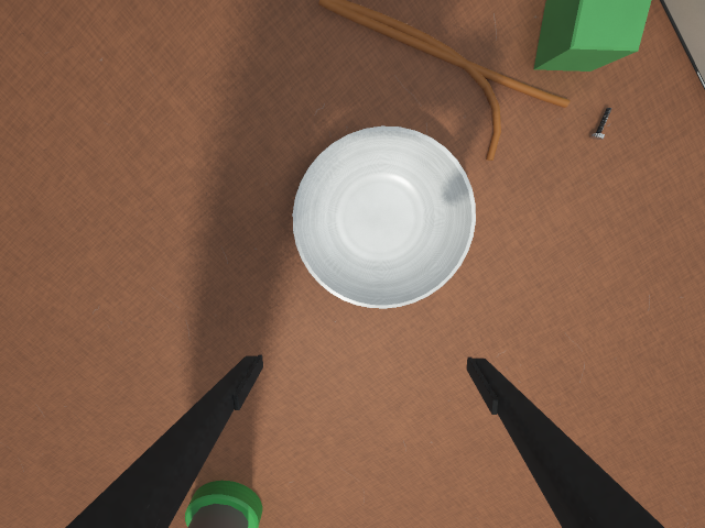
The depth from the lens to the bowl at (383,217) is 275 millimetres.
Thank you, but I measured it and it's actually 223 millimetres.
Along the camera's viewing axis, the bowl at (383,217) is 223 millimetres out.
